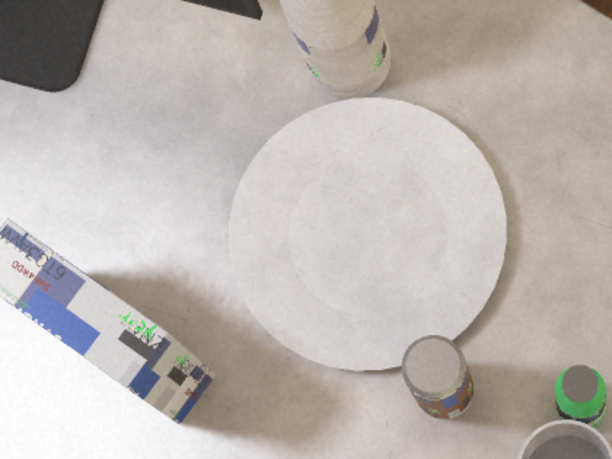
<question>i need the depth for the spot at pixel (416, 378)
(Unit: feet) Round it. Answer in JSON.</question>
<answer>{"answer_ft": 6}</answer>
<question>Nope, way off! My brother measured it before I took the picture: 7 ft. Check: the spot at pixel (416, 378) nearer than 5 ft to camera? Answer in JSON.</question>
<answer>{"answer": false}</answer>
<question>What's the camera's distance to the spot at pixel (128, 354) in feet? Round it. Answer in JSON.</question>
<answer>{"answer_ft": 7}</answer>
